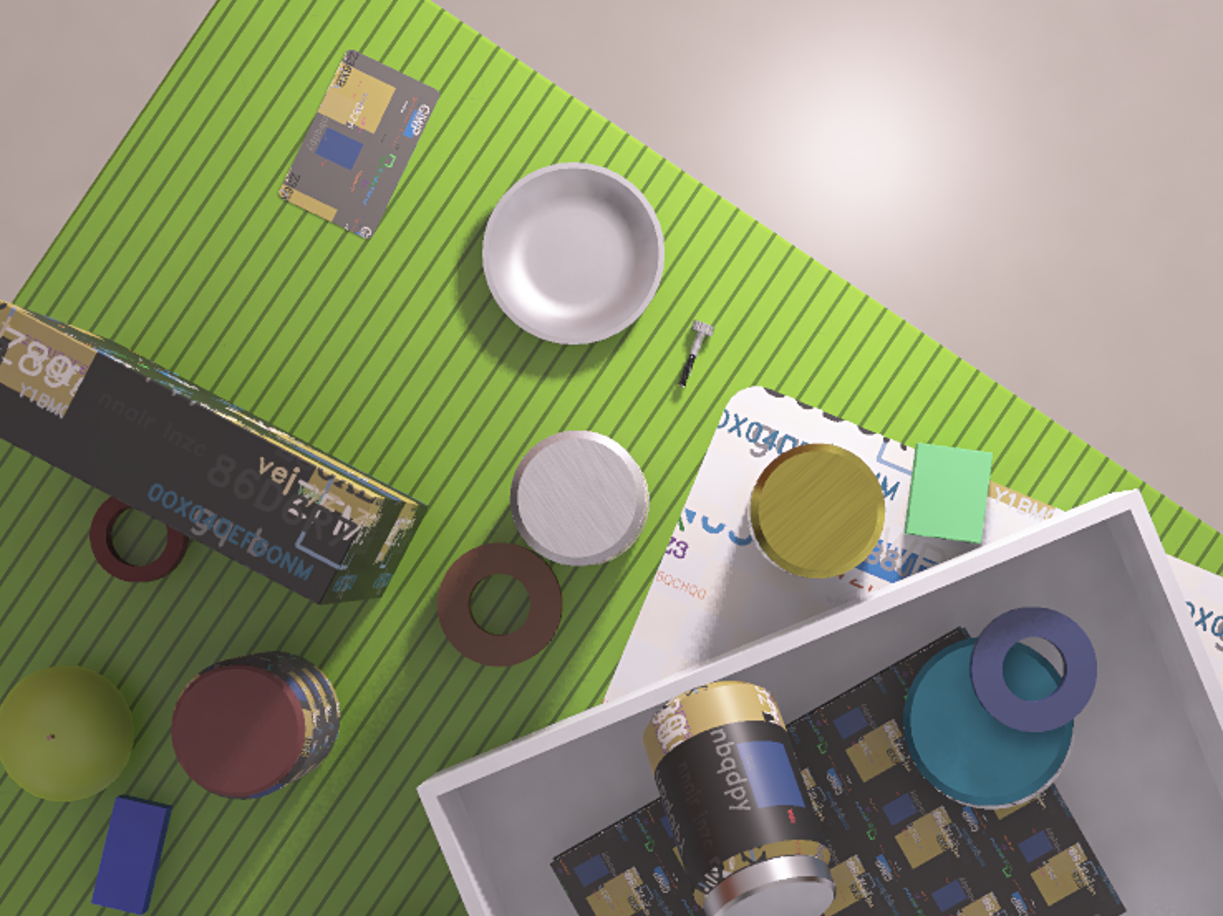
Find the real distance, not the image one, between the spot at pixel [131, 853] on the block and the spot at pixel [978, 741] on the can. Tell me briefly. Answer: roughly 0.44 m
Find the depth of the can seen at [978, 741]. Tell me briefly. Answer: 1.71 m.
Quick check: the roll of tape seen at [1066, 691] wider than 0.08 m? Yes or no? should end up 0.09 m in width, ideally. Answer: No
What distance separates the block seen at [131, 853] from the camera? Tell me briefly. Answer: Roughly 1.77 m.
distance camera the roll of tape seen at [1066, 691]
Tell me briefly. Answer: 1.69 m.
